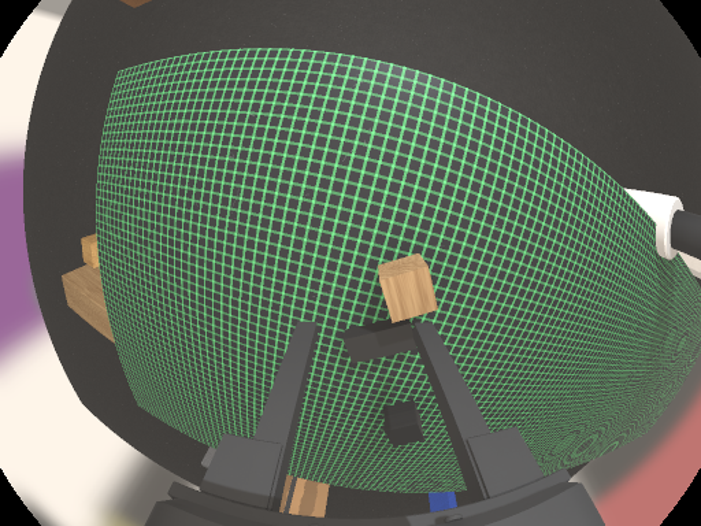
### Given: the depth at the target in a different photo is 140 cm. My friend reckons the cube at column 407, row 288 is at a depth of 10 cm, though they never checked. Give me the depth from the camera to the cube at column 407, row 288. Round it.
about 16 cm

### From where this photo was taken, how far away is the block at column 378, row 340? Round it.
about 20 cm

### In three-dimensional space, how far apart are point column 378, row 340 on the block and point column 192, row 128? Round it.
about 25 cm

